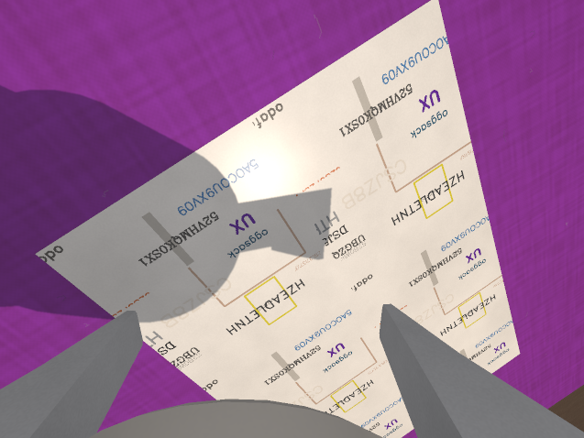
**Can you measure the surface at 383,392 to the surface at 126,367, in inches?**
Roughly 7.8 inches

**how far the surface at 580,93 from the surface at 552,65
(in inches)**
Roughly 1.3 inches

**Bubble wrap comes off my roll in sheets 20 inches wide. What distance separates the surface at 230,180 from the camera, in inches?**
Roughly 5.5 inches

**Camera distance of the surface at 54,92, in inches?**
Roughly 4.3 inches

